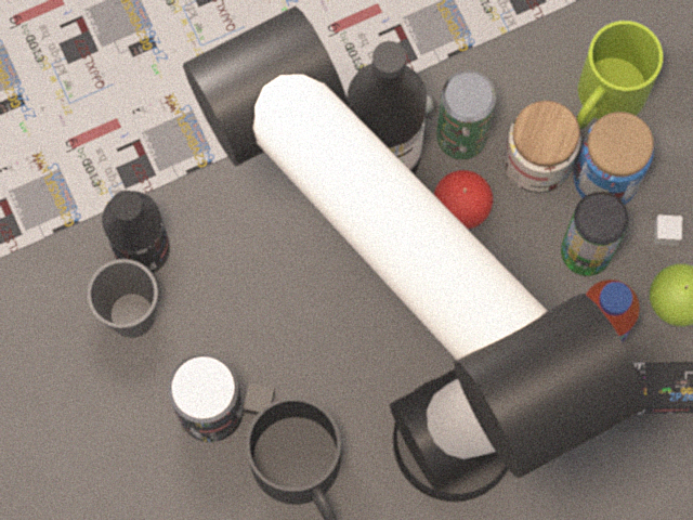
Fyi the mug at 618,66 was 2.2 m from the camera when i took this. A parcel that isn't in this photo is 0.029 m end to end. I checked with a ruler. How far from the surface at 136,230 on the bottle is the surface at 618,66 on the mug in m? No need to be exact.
0.5 m
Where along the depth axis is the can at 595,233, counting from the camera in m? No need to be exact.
2 m
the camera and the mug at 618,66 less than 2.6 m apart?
yes
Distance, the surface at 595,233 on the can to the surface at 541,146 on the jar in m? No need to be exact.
0.1 m
